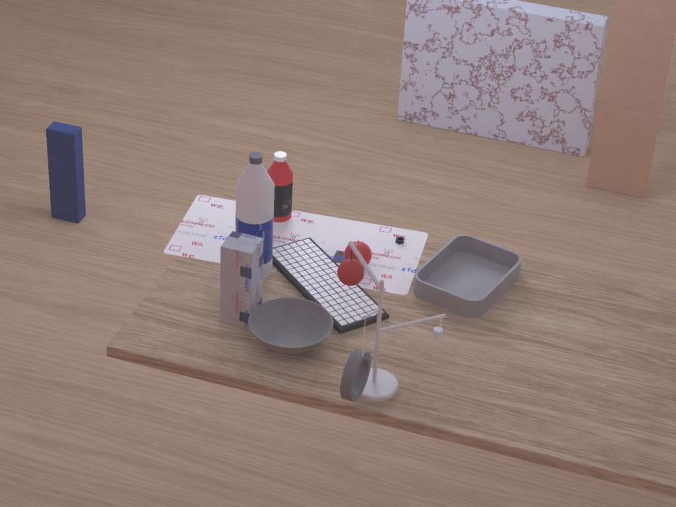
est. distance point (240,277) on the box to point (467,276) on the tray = 59 cm
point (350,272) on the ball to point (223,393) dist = 134 cm
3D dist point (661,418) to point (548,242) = 197 cm
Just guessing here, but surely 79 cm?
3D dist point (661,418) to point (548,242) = 197 cm
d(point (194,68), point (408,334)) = 289 cm
